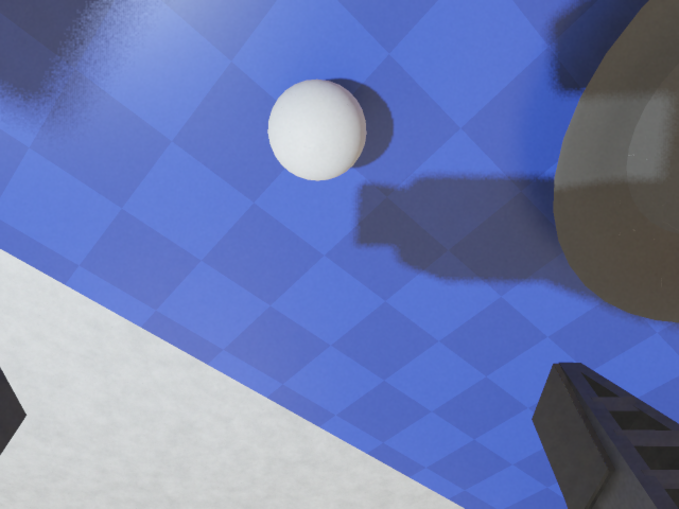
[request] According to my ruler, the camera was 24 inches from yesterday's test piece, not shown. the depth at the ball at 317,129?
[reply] Around 6.7 inches
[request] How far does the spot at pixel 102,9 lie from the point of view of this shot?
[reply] Around 7.2 inches
